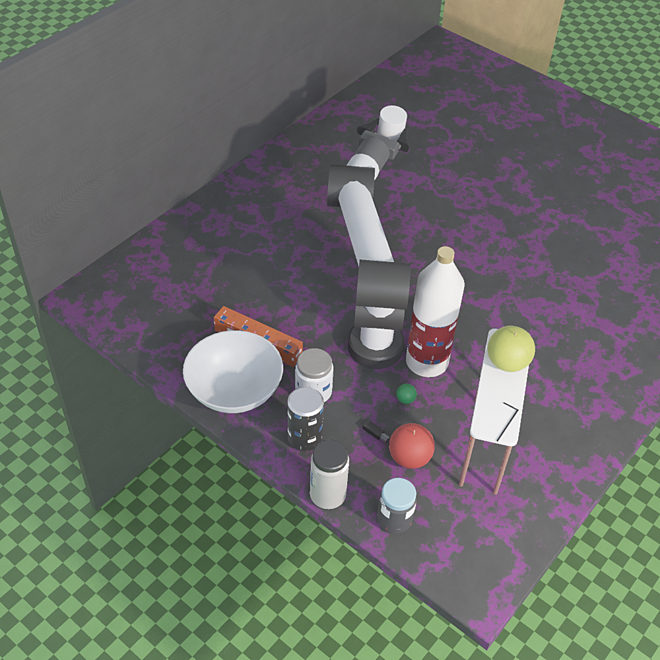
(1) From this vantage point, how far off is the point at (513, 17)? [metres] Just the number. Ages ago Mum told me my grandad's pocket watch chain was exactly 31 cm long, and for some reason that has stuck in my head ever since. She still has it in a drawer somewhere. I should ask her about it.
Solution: 3.22
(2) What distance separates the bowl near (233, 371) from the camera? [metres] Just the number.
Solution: 1.93
